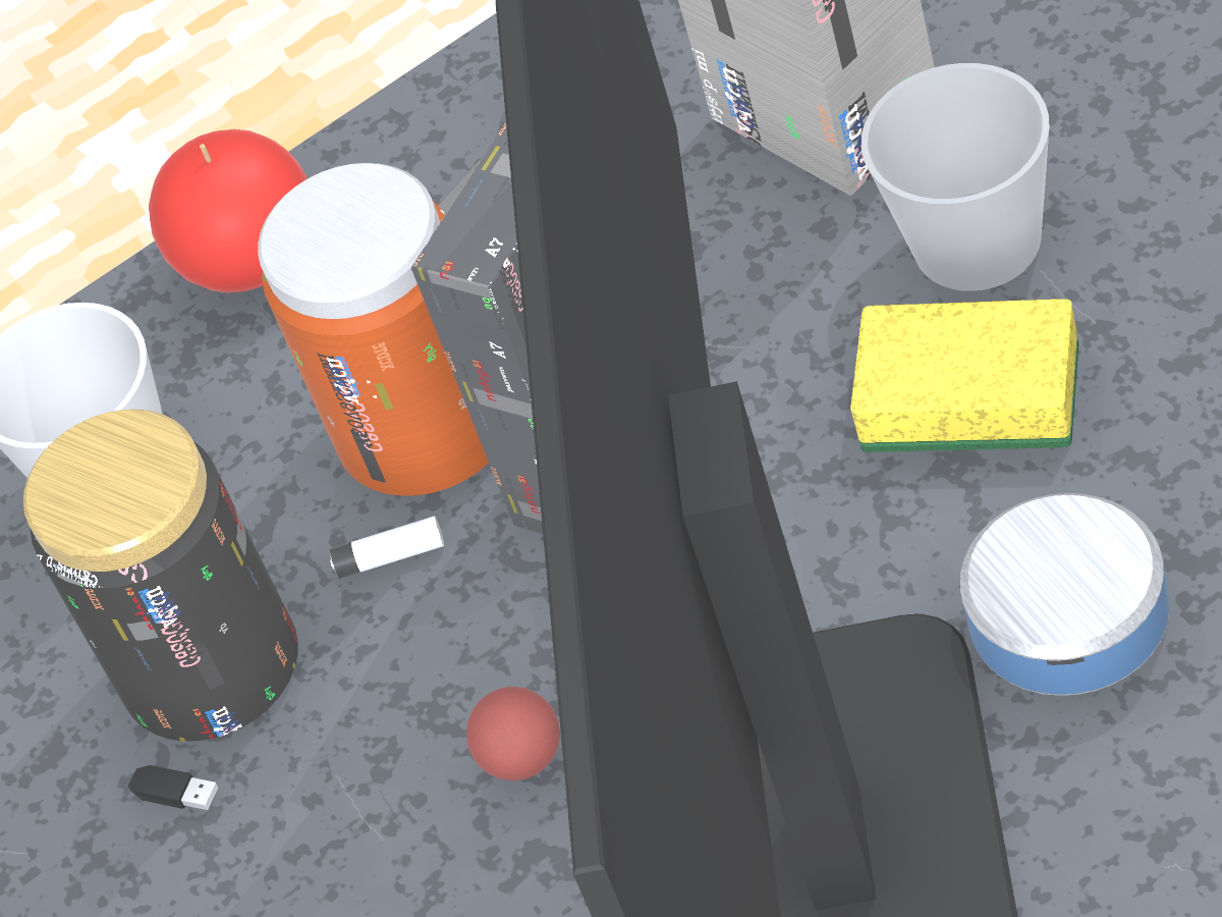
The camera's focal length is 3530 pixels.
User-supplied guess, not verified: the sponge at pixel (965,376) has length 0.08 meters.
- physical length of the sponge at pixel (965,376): 0.1 meters
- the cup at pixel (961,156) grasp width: 0.08 meters
